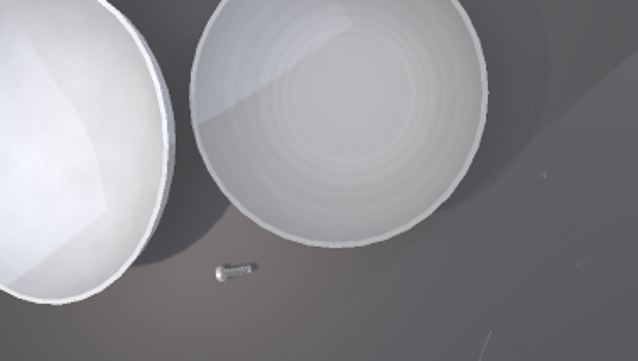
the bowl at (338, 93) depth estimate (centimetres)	40
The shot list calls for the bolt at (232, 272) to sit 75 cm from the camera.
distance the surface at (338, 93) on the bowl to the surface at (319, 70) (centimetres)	1.8
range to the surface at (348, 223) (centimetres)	37.9
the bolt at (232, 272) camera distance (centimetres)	42.6
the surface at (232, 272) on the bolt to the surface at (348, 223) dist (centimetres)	9.2
